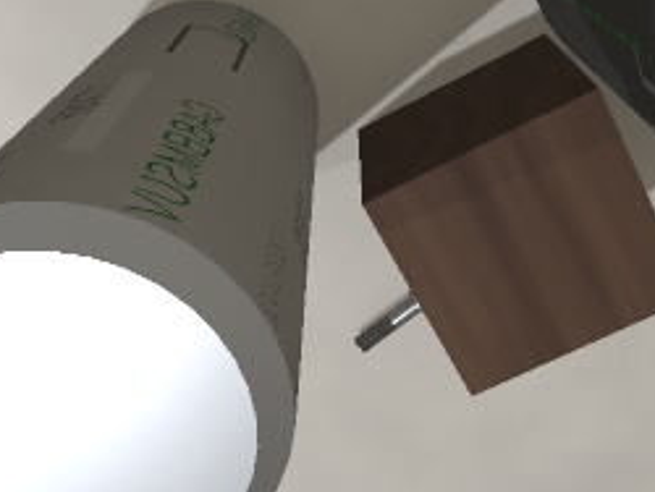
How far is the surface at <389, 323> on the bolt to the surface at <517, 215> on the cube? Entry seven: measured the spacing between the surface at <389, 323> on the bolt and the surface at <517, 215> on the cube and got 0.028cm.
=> I think there's been a mix-up: it looks like 7cm, not 0.028cm.
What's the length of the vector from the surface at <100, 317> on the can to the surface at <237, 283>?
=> 1.5cm.
